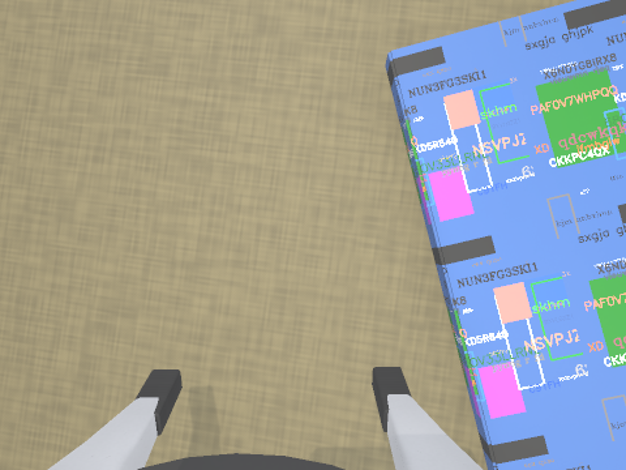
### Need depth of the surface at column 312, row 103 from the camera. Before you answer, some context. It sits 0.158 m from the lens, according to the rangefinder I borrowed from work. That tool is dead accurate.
The surface at column 312, row 103 has a depth from the camera of 0.158 m.

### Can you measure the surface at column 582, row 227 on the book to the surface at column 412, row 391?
A string stretched from the surface at column 582, row 227 on the book to the surface at column 412, row 391 would measure 0.084 m.

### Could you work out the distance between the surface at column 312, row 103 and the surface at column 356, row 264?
Straight-line distance, the surface at column 312, row 103 to the surface at column 356, row 264: 0.066 m.

